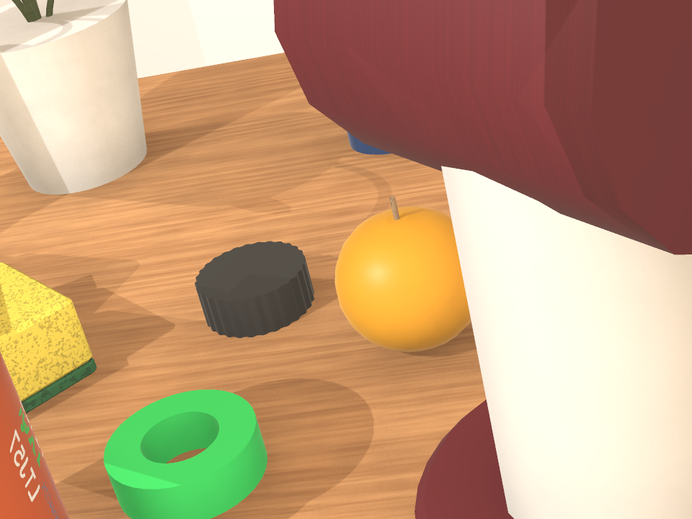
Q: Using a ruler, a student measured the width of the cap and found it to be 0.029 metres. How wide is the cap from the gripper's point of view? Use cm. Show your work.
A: Actual size ≈ 2.9 cm, as given
There's nothing to calculate: the width is 2.9 cm.
